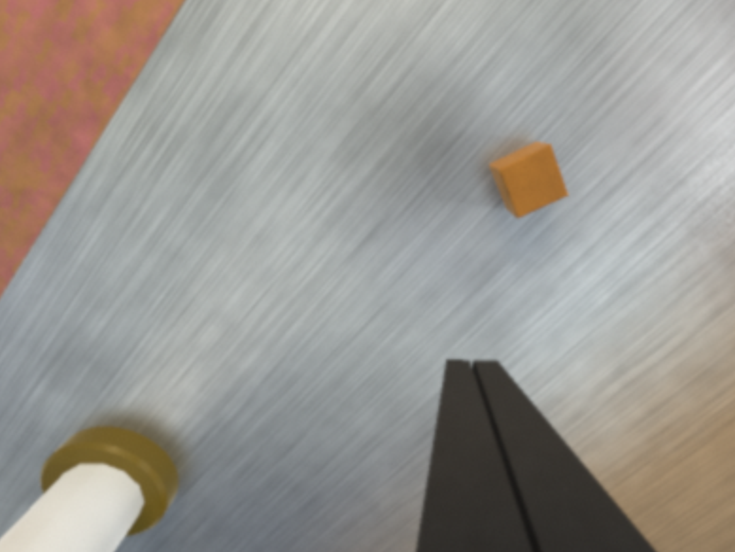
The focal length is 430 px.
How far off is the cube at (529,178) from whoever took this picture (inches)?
8.6 in
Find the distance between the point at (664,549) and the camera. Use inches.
13.1 in
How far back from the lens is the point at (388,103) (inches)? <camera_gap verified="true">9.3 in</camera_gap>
9.3 in
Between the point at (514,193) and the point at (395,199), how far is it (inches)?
2.7 in
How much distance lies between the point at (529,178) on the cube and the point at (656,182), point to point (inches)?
3.4 in
